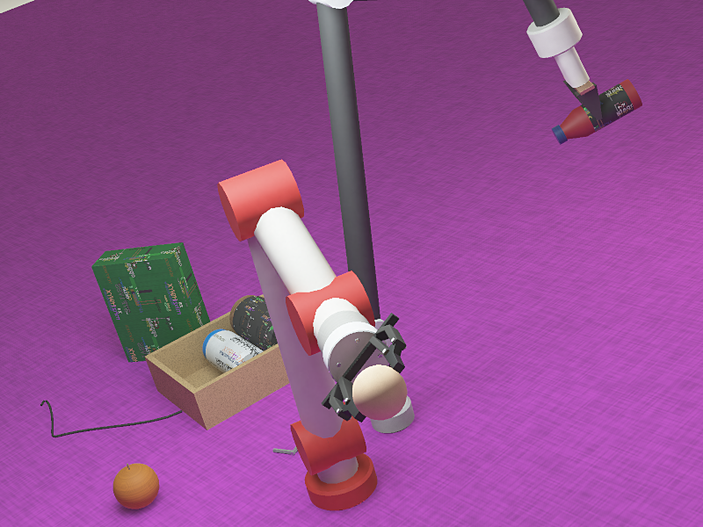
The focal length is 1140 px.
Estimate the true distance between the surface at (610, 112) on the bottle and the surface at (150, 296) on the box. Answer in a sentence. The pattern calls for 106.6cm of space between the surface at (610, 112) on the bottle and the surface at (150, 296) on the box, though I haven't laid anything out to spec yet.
As the crow flies, the surface at (610, 112) on the bottle to the surface at (150, 296) on the box is 88.9cm.

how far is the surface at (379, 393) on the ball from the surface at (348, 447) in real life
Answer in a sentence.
The distance from the surface at (379, 393) on the ball to the surface at (348, 447) is 46.4cm.

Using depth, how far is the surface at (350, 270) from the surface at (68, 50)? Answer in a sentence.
The straight-line distance between the surface at (350, 270) and the surface at (68, 50) is 356.2cm.

